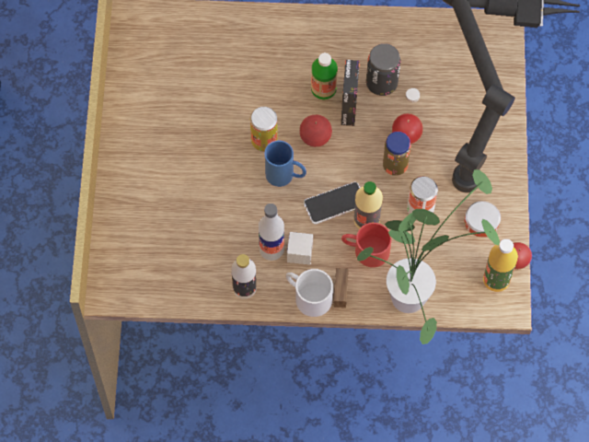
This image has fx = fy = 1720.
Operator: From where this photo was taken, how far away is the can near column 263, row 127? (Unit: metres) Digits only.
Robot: 4.17
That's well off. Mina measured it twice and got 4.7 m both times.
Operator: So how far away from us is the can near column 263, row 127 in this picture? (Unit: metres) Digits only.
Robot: 4.7
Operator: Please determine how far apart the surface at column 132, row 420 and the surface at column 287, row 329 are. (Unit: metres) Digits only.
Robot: 0.58
